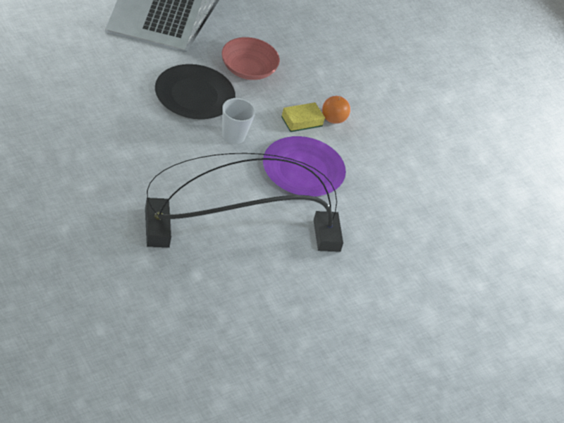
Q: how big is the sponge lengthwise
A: 0.4 ft, roughly.
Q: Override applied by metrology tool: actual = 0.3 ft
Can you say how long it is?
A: It's 0.3 ft long.
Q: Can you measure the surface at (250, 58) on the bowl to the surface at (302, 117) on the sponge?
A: 0.8 ft
